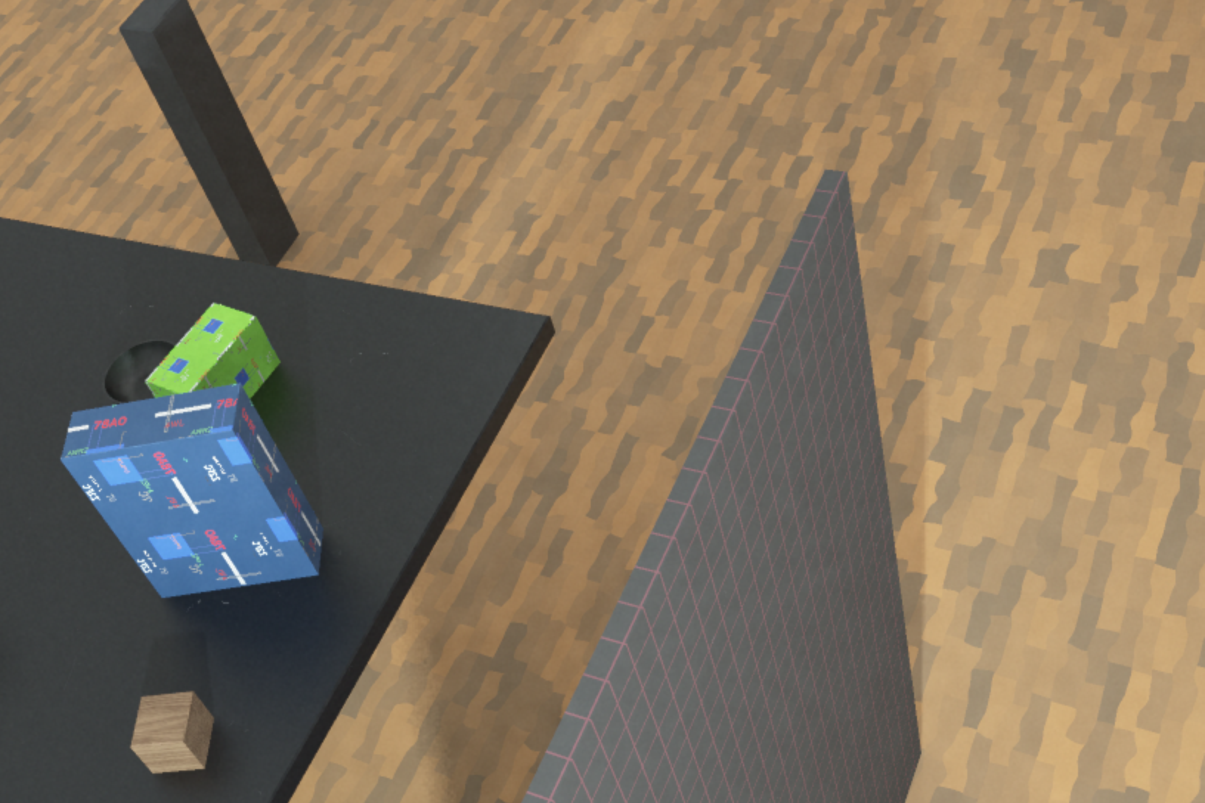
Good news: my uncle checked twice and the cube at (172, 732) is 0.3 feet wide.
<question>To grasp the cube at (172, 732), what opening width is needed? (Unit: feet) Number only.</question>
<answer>0.3</answer>
